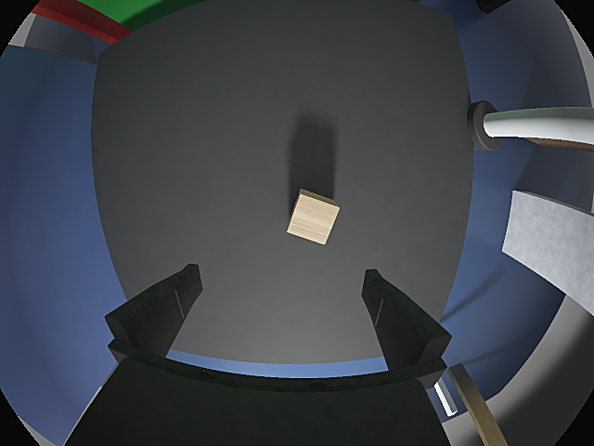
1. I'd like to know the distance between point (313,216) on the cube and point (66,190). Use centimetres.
51.6
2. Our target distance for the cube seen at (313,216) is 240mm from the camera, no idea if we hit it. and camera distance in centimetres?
25.1
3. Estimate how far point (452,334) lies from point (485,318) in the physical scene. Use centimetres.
40.2
